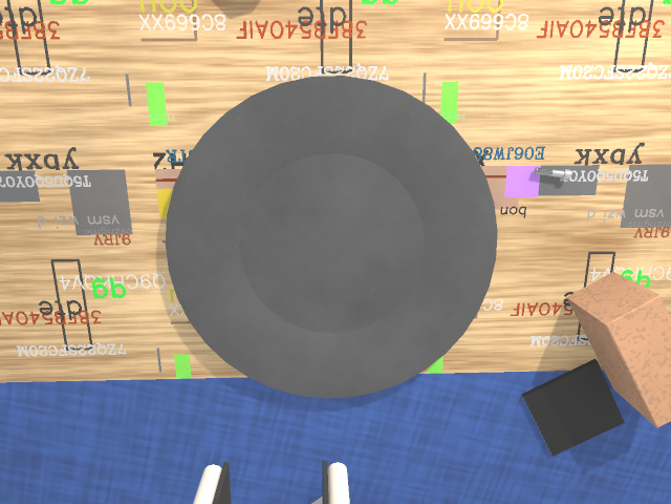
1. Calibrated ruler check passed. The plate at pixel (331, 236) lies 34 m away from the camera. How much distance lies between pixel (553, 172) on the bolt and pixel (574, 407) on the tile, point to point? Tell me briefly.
Approximately 19.2 cm.
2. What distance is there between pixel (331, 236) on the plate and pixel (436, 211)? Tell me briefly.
approx 7.6 cm
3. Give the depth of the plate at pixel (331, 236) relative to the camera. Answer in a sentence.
About 33.7 cm, going by the photo. Is 34 m a typo?
